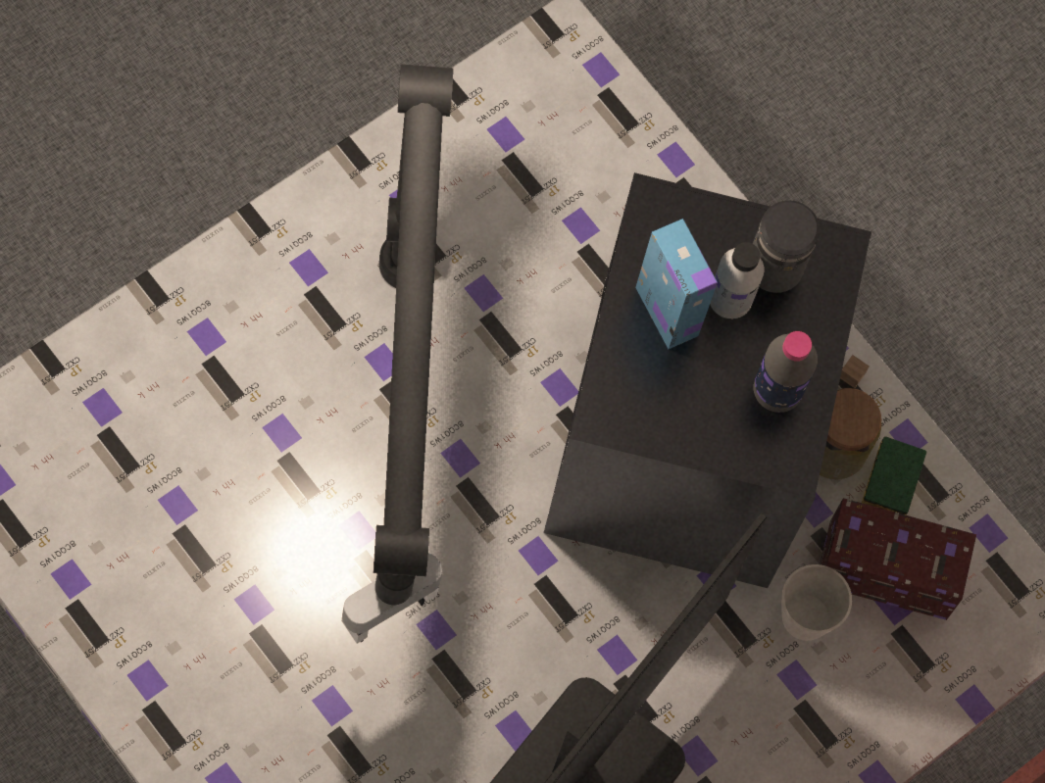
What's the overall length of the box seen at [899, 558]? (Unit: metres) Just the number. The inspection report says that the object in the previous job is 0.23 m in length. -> 0.17
